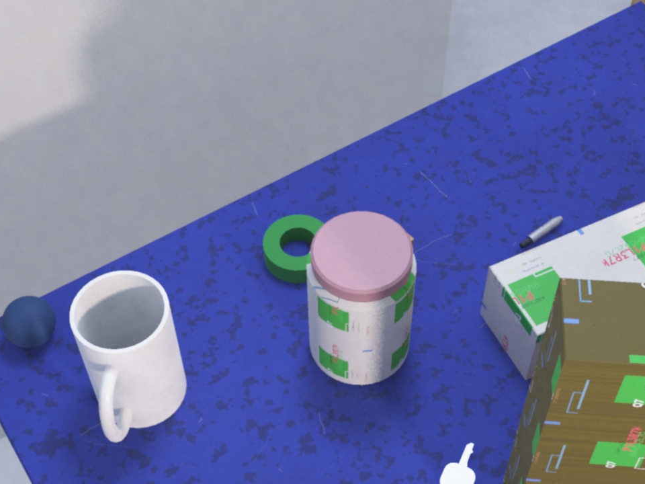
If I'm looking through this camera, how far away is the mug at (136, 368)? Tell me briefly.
About 0.794 m from the camera.

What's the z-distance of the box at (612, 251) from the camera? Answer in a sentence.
Its depth is about 0.875 m.

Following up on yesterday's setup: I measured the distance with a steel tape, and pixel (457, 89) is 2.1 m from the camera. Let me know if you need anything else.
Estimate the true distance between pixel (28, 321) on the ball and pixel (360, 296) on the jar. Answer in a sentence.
It comes to 0.283 m.

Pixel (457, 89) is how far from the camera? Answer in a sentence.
That's 2.1 m.

